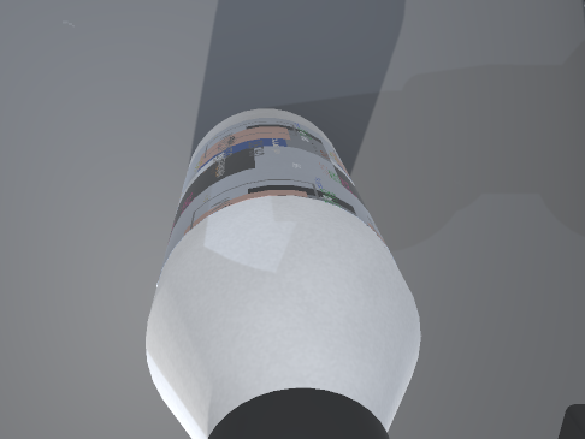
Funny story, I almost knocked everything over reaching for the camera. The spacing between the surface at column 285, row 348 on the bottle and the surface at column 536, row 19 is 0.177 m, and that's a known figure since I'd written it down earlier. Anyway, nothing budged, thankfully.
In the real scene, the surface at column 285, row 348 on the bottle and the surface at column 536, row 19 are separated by 0.177 m, point to point.
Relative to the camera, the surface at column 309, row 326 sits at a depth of 0.11 m.
